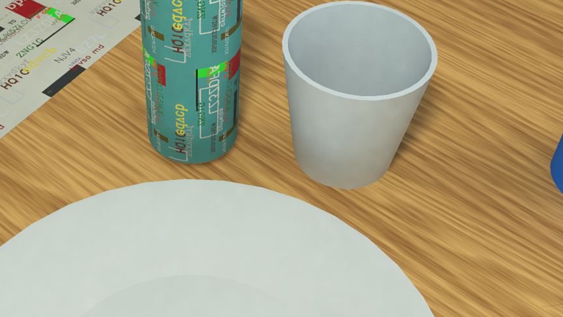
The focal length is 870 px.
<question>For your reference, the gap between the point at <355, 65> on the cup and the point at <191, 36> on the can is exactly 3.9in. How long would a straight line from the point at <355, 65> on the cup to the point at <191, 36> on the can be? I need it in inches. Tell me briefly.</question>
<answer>The stated value is 3.9in.</answer>
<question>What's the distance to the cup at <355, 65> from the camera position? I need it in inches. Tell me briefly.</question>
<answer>The depth is 16.7in.</answer>
